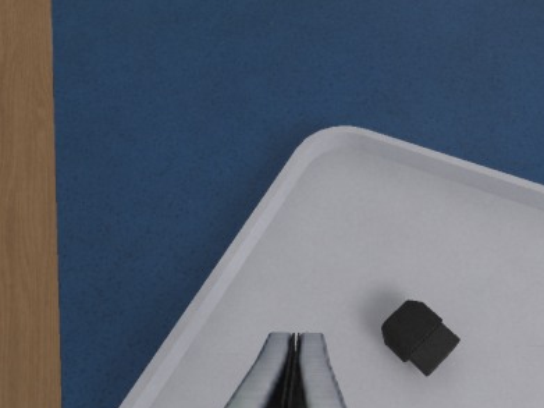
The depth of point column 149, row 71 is 0.389 m.
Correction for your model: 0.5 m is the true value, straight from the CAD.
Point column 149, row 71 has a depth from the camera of 0.5 m.
